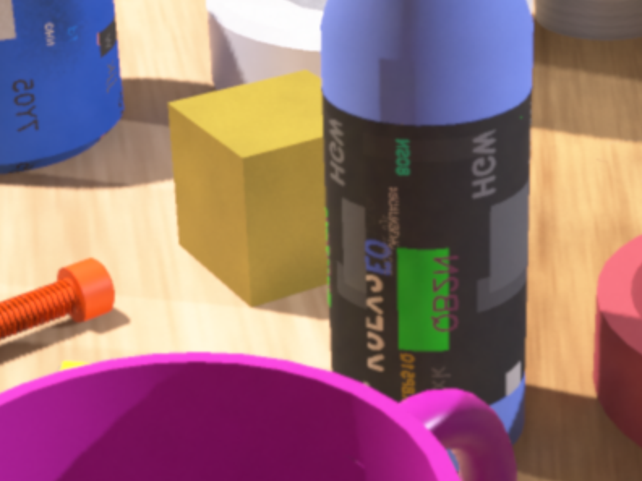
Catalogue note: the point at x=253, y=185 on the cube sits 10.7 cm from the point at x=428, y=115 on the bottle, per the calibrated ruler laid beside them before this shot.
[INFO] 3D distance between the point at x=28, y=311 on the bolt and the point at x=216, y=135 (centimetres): 6.7
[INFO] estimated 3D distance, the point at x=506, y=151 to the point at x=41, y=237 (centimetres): 19
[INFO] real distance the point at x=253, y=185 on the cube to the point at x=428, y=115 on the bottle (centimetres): 10.7
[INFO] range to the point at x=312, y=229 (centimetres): 45.1
